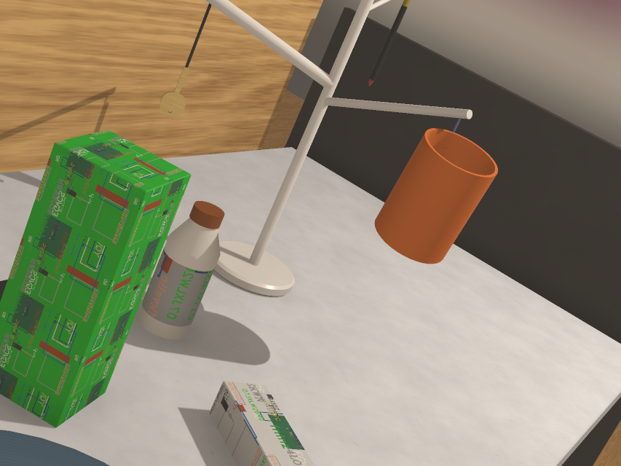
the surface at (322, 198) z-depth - 153 centimeters
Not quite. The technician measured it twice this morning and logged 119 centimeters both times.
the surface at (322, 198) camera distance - 119 centimeters
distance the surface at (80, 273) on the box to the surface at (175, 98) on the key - 30 centimeters
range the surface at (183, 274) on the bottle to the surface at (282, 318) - 15 centimeters
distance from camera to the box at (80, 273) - 57 centimeters
